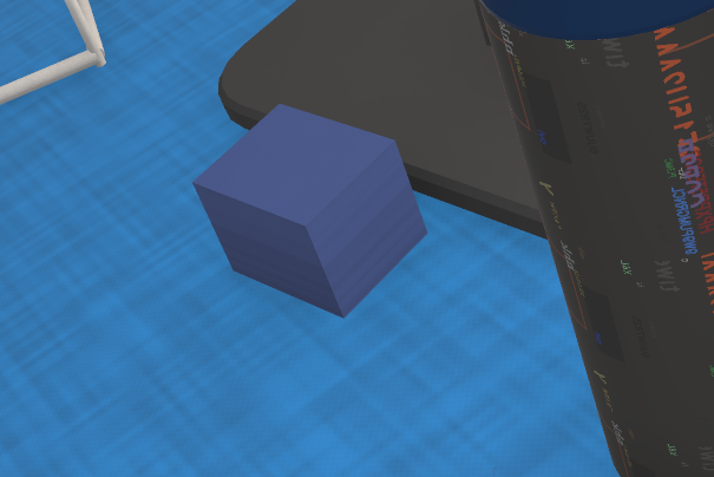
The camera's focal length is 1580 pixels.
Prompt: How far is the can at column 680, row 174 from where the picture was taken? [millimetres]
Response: 267

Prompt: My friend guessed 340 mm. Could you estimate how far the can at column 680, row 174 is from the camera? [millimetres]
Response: 267

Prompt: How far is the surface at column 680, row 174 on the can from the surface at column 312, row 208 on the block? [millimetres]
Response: 147

